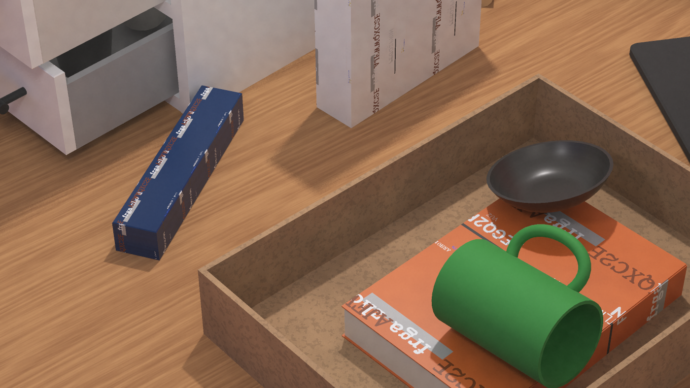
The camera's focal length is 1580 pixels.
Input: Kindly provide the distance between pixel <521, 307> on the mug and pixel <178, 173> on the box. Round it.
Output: The segment joining pixel <521, 307> on the mug and pixel <178, 173> on the box has a length of 15 inches.
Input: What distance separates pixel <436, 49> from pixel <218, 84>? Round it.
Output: Straight-line distance, pixel <436, 49> to pixel <218, 84>: 9 inches.
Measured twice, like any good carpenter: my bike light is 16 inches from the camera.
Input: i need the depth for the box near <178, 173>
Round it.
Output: The camera sees the box near <178, 173> at a depth of 56 inches.
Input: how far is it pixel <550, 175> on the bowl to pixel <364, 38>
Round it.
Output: A straight line from pixel <550, 175> on the bowl to pixel <364, 38> would be 9 inches long.
